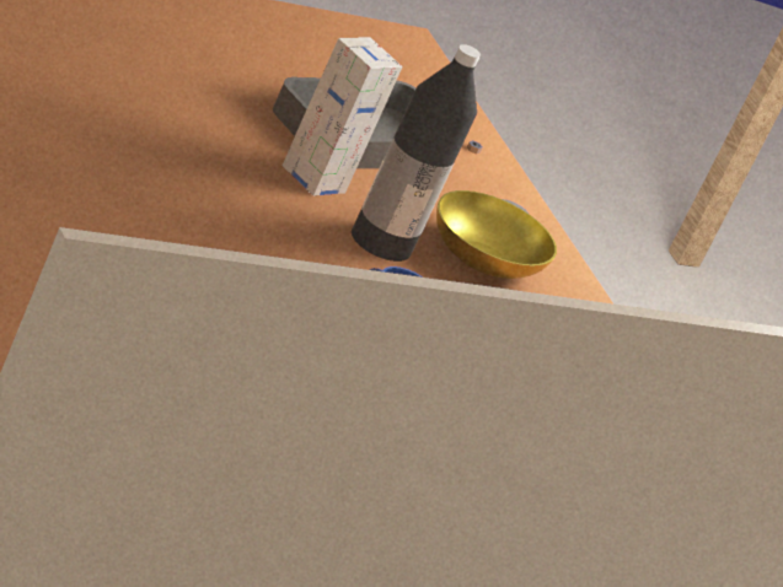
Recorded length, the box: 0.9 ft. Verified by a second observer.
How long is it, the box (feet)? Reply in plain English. It's 0.9 ft.
